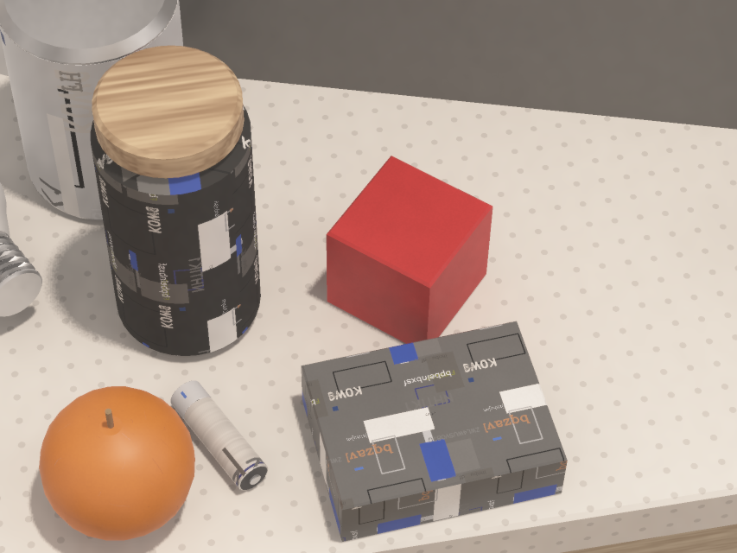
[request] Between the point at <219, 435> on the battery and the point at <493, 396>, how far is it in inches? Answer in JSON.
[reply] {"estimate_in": 4.4}
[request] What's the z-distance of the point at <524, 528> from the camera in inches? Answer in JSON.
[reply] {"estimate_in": 31.1}
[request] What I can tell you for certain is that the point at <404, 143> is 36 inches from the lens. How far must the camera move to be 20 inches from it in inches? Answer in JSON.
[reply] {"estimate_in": 16}
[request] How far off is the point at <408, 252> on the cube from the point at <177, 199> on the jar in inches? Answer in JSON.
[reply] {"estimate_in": 4.3}
